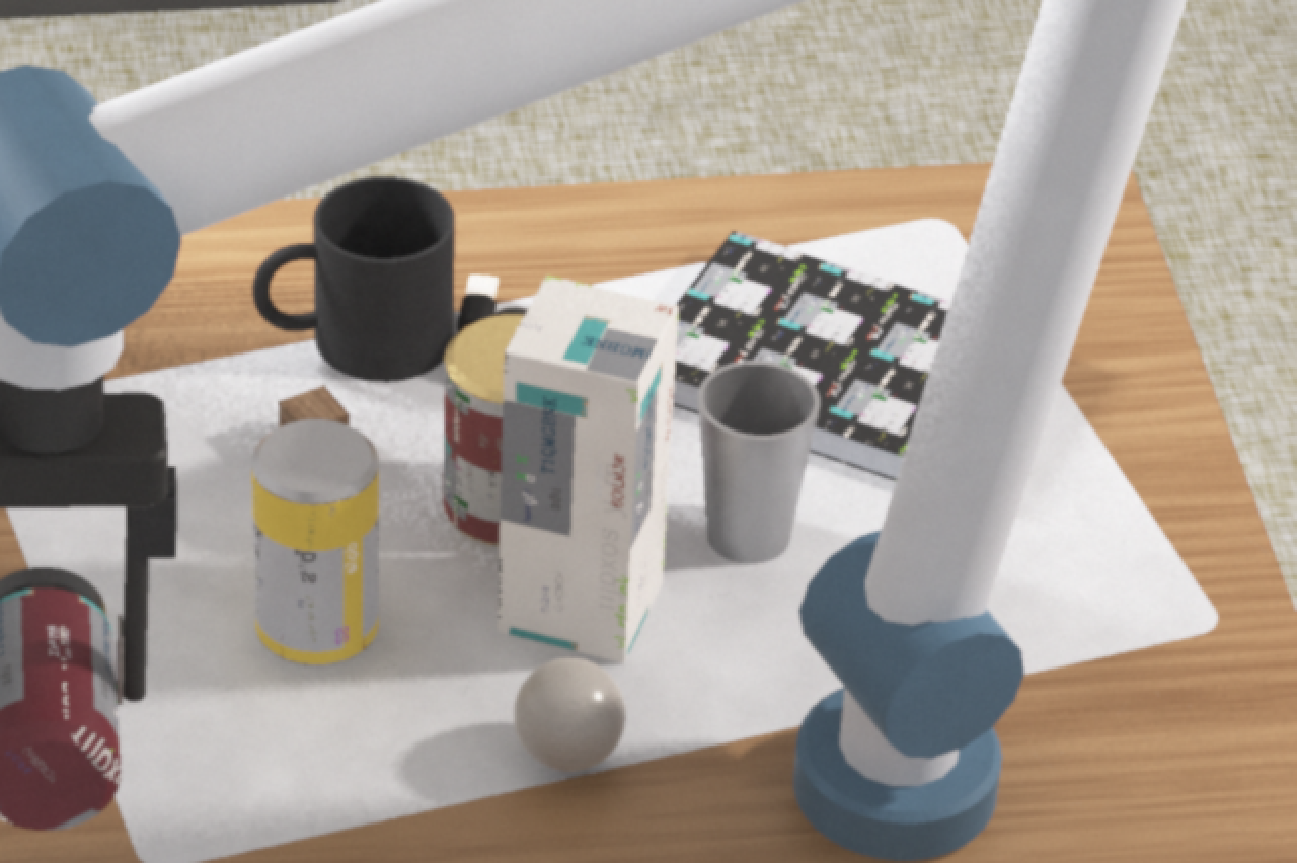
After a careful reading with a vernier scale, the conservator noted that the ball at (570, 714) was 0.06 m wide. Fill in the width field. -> 0.06 m, as you mentioned.
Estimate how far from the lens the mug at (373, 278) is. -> 2.55 m.
